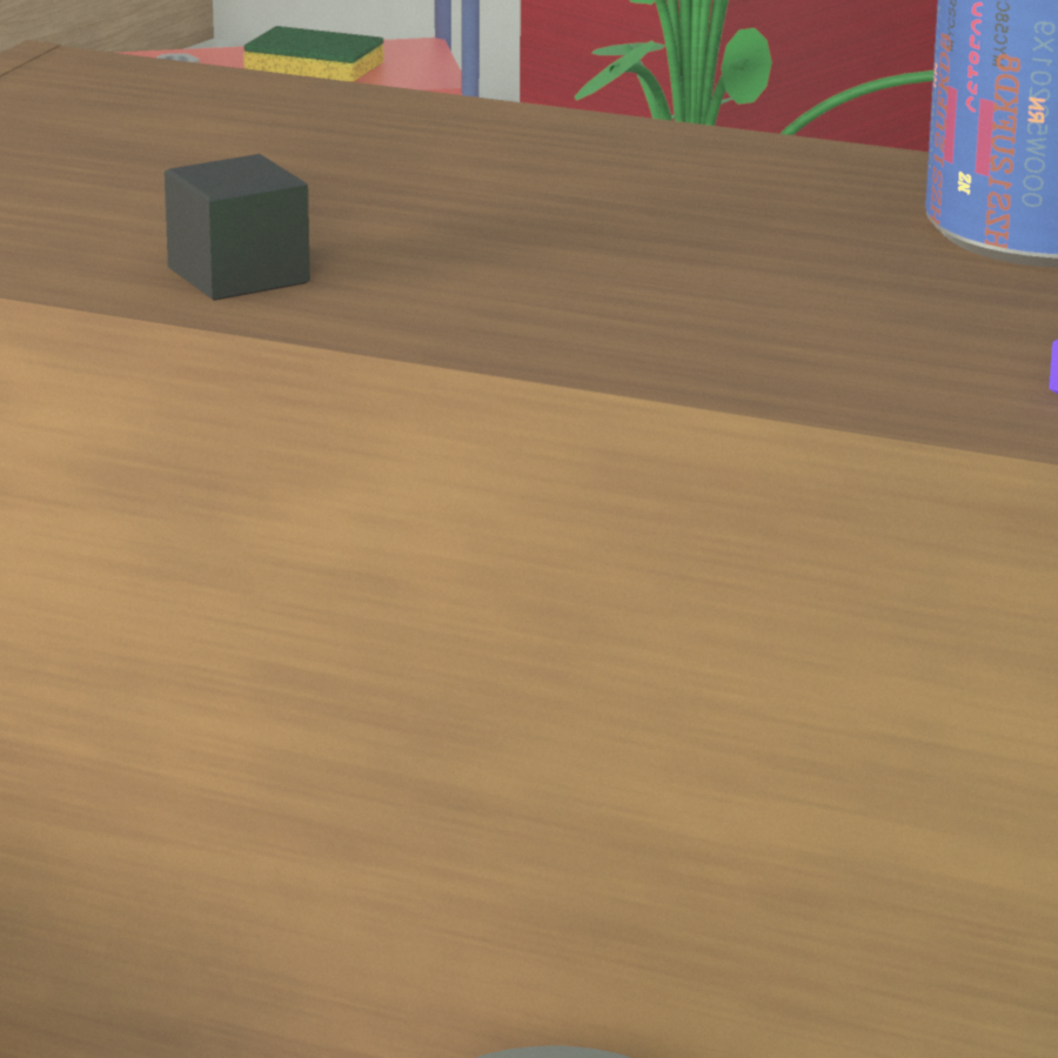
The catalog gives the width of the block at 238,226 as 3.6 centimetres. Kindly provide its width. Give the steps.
True size = 3.6 cm (from the question)
No estimate is needed, so the answer is 3.6 cm.
